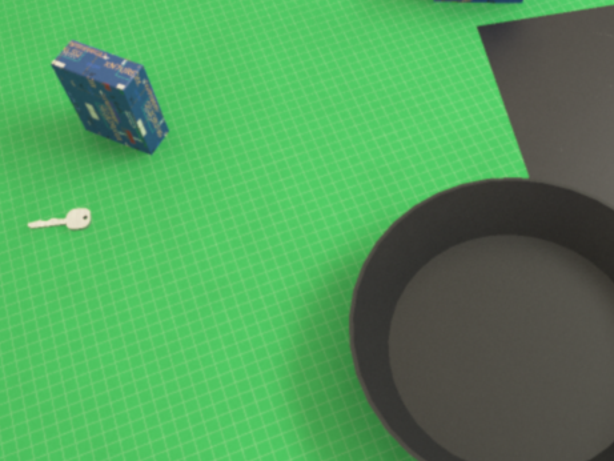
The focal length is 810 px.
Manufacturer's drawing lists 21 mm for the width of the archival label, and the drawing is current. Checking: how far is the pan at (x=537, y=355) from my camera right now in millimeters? It's roughly 574 mm from the lens.
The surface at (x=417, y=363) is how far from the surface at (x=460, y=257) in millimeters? It comes to 93 mm.
